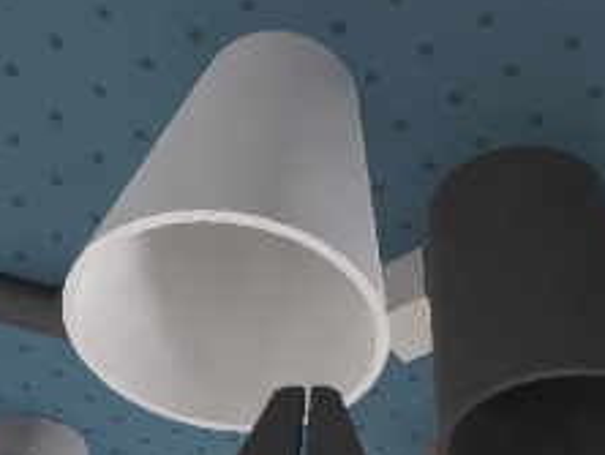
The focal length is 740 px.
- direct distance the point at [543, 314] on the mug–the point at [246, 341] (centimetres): 9
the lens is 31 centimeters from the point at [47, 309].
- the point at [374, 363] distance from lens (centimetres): 18
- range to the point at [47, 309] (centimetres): 31
